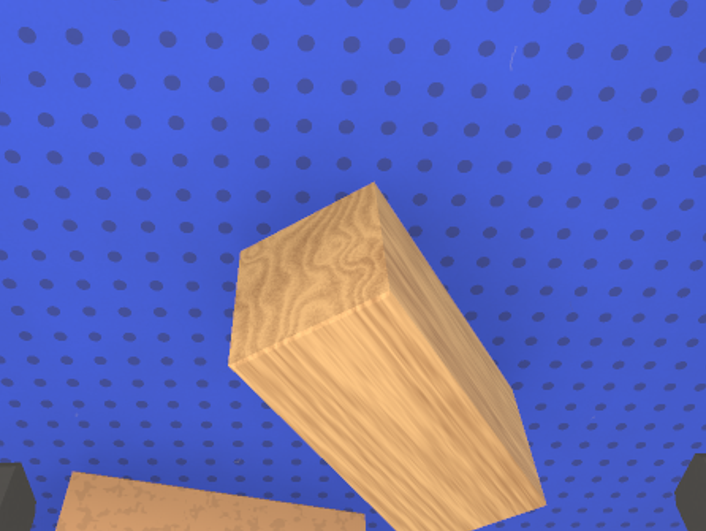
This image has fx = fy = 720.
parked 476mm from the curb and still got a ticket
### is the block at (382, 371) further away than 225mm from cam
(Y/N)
N

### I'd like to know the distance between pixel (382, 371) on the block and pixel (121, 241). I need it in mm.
Around 72mm

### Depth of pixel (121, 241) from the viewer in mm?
Around 172mm

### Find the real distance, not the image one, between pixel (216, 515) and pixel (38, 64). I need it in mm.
Around 150mm

